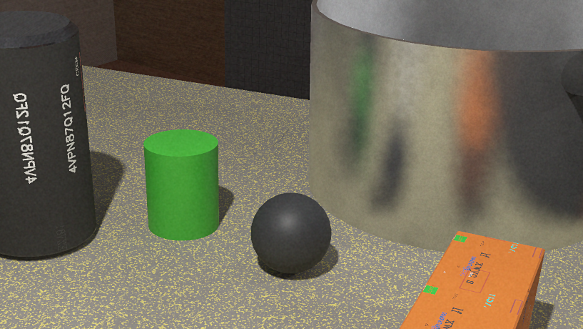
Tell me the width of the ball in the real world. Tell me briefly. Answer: About 41 mm.
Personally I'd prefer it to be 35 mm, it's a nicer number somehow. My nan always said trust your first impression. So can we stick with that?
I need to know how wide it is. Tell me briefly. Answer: Around 41 mm, I'd say.
